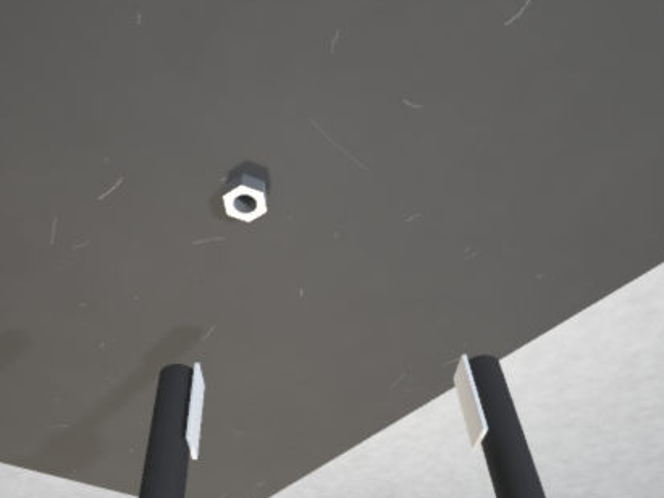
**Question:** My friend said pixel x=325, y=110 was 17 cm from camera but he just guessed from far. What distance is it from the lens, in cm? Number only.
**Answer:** 20.5

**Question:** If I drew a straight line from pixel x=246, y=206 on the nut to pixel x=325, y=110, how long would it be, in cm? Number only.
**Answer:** 5.3

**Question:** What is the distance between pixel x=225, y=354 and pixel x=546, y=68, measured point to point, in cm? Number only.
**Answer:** 21.2

